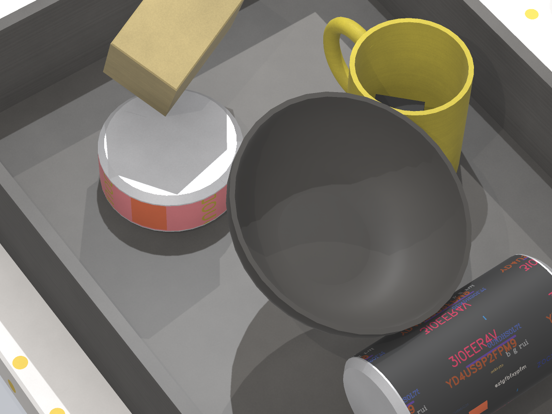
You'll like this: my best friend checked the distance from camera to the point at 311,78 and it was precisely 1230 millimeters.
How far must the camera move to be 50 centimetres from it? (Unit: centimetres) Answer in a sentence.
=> That comes to 73 centimetres.
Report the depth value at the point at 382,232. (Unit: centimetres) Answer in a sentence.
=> The z-distance from the camera to the point at 382,232 is 111.2 centimetres.
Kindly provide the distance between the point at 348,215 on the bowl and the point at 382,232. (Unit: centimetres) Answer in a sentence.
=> The vector from the point at 348,215 on the bowl to the point at 382,232 has a length of 2.1 centimetres.
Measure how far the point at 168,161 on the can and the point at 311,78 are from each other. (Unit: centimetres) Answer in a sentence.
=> Between the point at 168,161 on the can and the point at 311,78, the distance is 12.9 centimetres.
